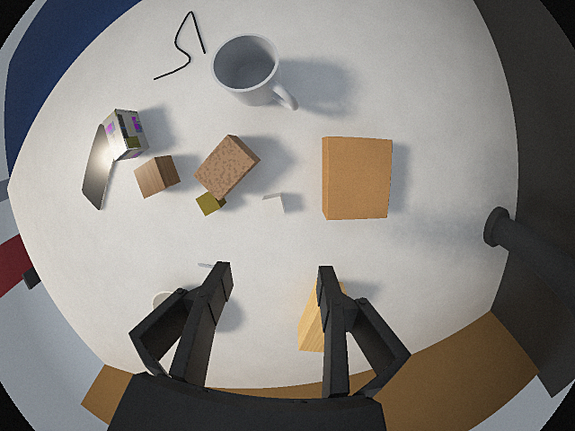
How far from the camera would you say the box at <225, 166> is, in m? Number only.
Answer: 0.226
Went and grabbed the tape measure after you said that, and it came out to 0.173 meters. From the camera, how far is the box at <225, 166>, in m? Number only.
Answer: 0.173
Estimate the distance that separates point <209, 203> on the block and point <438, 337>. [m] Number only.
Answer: 0.509
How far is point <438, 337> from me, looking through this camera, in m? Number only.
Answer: 0.311
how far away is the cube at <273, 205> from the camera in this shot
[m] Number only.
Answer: 0.2
